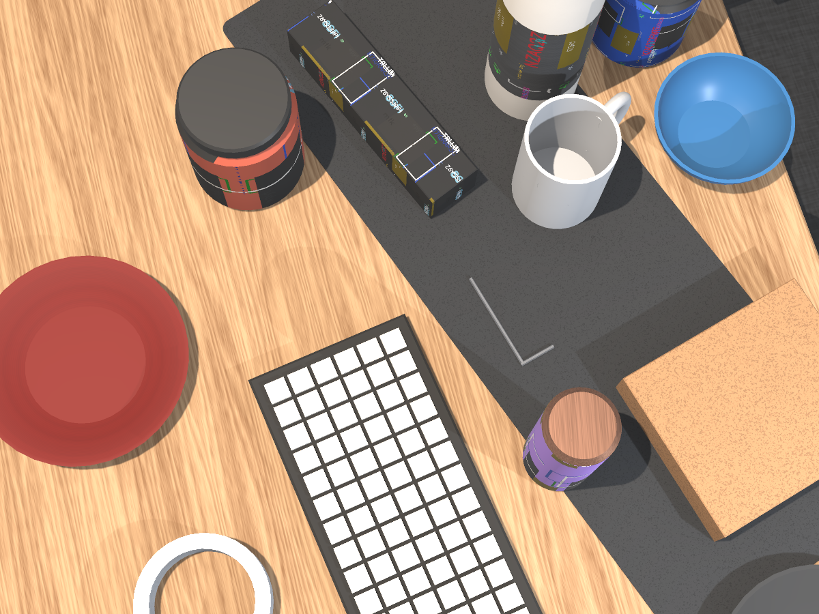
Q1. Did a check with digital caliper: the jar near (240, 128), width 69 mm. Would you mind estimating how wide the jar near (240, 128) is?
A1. 69 mm wide.

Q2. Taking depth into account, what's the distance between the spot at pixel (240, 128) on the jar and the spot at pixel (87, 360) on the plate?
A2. It comes to 178 mm.

